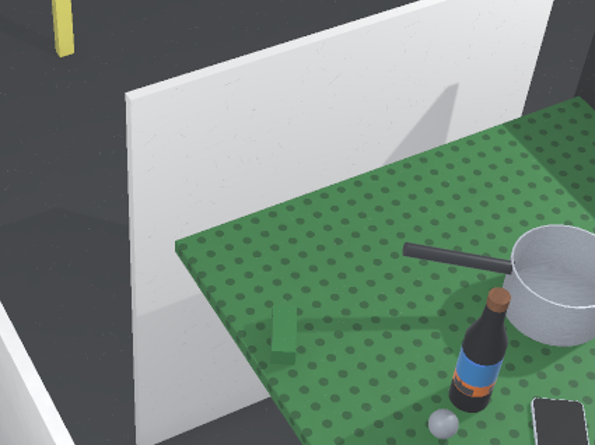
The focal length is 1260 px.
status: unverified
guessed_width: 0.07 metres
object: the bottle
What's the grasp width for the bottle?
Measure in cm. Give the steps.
Depth ≈ 175.4 cm
Edges: (462, 343), (502, 355)
Span in pixels = √((502 - 462)² + (355 - 343)²) = 42 px
Real span = depth × span in pixels / focal length = 175.4 × 42 / 1260 = 5.8 cm
